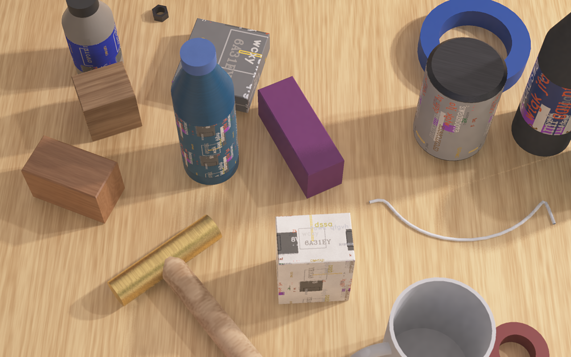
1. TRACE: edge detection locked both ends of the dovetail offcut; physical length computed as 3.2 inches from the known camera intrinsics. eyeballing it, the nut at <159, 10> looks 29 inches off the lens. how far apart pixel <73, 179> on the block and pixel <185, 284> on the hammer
roughly 5.6 inches
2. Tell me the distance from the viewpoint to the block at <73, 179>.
Its depth is about 34.2 inches.
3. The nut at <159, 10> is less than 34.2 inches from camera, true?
Nope
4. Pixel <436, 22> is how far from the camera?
Approximately 39.3 inches.
